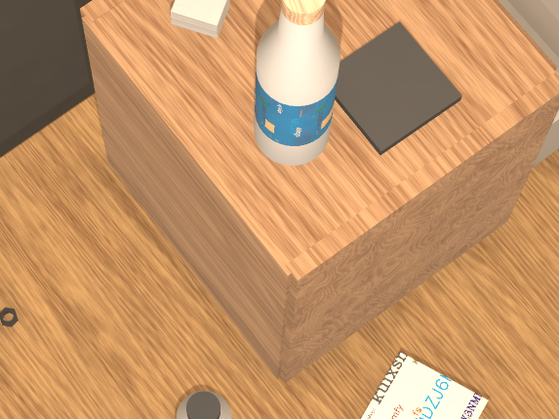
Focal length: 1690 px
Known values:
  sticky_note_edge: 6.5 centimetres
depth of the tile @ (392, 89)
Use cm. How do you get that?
Physical size ≈ 8.3 cm
Opposite edges: (348, 116), (431, 59)
Size in the image = sqrt((431 - 348)^2 + (116 - 59)^2) = 101 px
Distance from the camera = focal length * physical size / size in the image = 1690 * 8.3 / 101 = 138.9 cm
